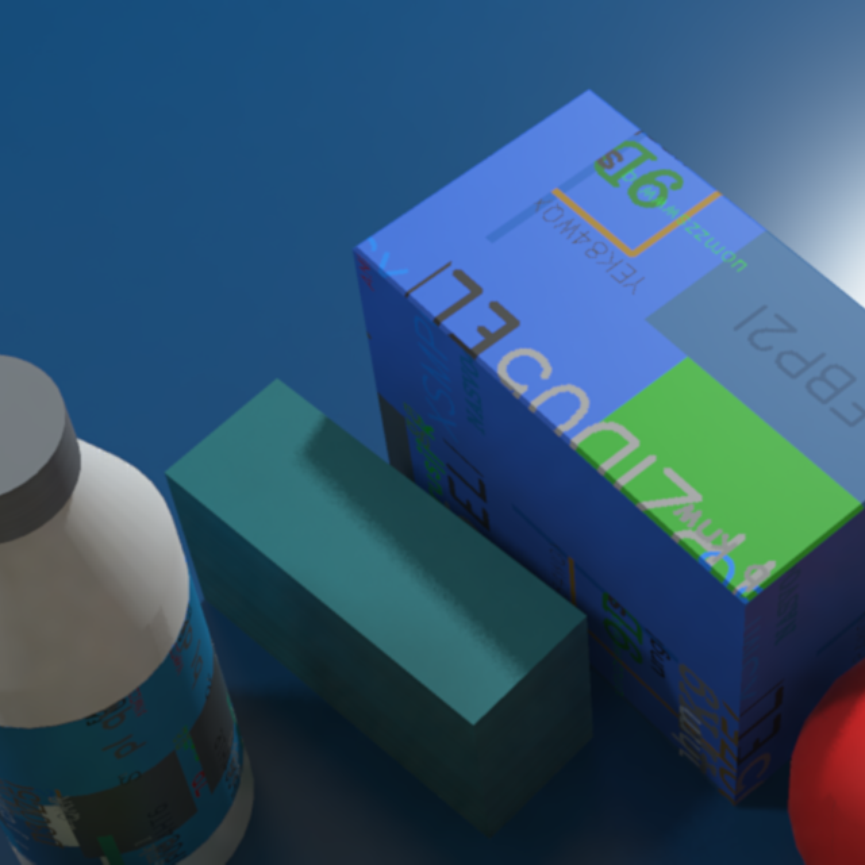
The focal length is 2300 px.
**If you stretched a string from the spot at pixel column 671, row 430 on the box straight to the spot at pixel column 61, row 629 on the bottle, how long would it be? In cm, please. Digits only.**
12.1

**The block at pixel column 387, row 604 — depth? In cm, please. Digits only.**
45.8

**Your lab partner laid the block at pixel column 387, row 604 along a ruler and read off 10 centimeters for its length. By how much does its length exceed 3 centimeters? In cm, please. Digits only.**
7

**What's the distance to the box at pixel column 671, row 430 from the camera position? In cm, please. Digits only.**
42.9

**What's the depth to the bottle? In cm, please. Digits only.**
38.6

